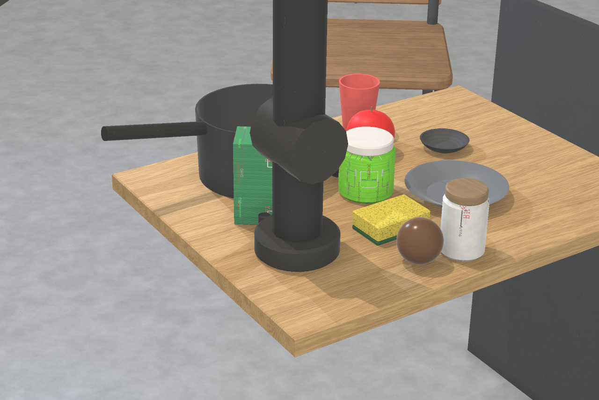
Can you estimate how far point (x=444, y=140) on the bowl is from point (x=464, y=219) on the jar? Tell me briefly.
The Euclidean distance from point (x=464, y=219) on the jar to point (x=444, y=140) on the bowl measures 0.41m.
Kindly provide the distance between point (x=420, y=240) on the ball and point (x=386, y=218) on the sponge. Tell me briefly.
Straight-line distance, point (x=420, y=240) on the ball to point (x=386, y=218) on the sponge: 0.11m.
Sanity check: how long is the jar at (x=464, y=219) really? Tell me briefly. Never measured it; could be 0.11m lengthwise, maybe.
The longest visible dimension of the jar at (x=464, y=219) is 0.12m.
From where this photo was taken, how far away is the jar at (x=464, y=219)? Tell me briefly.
The range from the camera to the jar at (x=464, y=219) is 1.65m.
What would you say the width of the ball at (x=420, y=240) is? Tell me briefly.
The width of the ball at (x=420, y=240) is 0.06m.
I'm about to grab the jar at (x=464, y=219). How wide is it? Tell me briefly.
The physical width of the jar at (x=464, y=219) comes out to 0.06m.
